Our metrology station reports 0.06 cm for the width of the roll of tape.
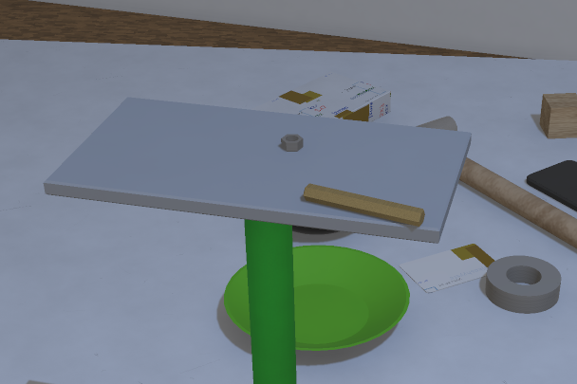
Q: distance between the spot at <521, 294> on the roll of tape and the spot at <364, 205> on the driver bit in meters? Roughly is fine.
0.5 meters

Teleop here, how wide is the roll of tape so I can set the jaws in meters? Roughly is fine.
I think there's been a mix-up: it looks like 0.06 meters, not 0.06 cm.

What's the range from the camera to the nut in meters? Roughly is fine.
0.55 meters

